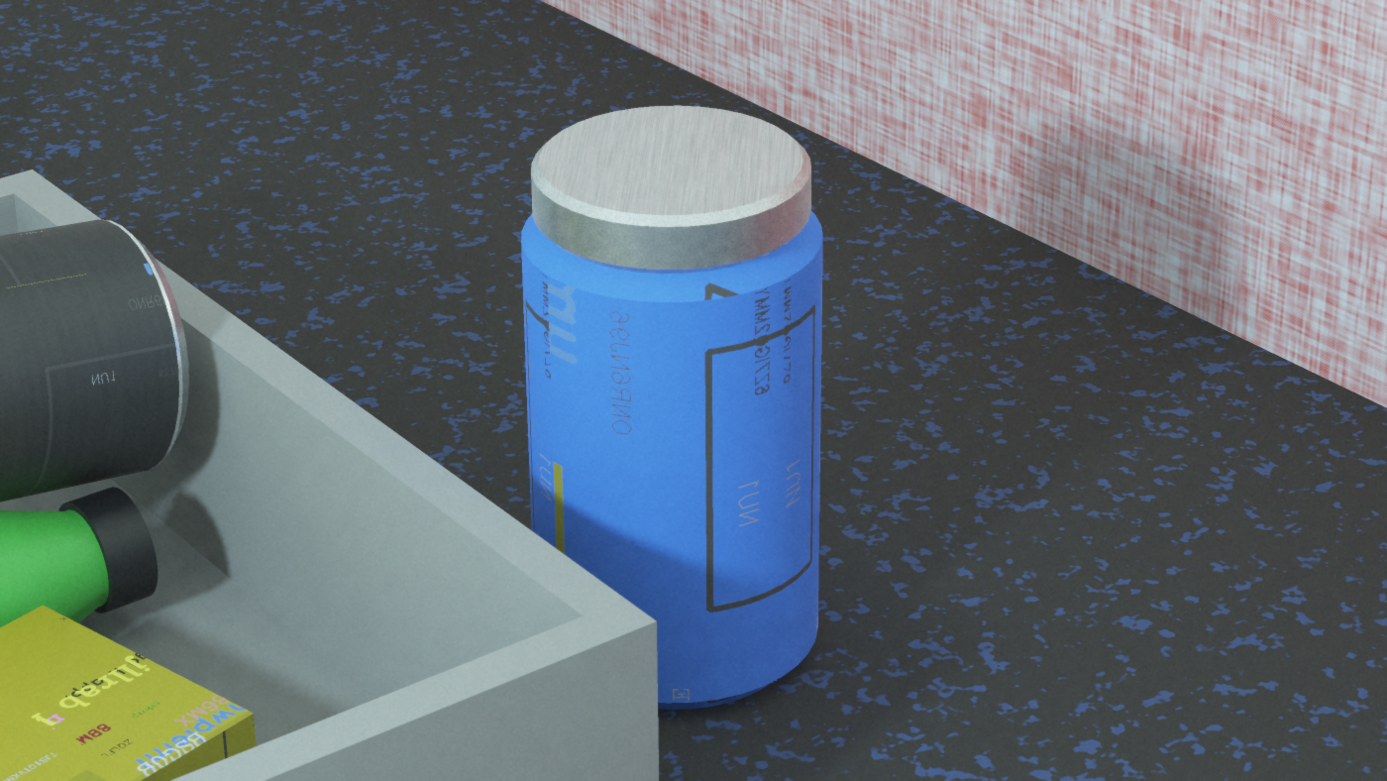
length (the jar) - 14.9 centimetres
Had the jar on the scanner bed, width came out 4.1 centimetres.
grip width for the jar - 4.1 centimetres
